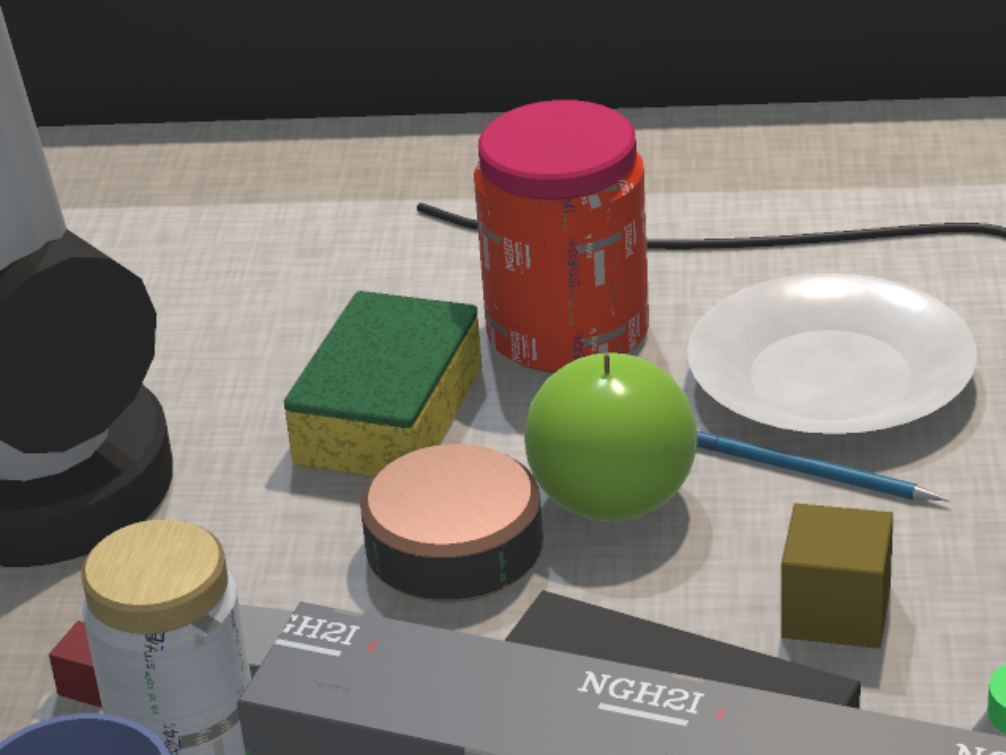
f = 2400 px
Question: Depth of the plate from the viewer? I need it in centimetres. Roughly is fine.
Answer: 125 cm

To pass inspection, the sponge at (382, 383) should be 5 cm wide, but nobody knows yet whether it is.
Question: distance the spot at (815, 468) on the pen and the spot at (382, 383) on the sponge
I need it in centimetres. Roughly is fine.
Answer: 22 cm

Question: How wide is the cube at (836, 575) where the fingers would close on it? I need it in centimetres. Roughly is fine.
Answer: 5 cm

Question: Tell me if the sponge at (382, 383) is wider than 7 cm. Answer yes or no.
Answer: yes

